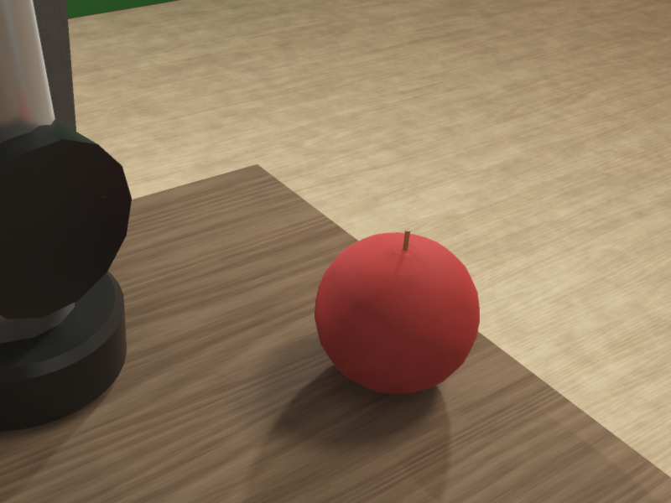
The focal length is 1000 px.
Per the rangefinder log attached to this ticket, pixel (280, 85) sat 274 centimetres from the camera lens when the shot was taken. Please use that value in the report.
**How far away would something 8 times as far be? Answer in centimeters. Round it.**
2192 centimetres

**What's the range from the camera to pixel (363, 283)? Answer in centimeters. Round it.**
Around 44 centimetres

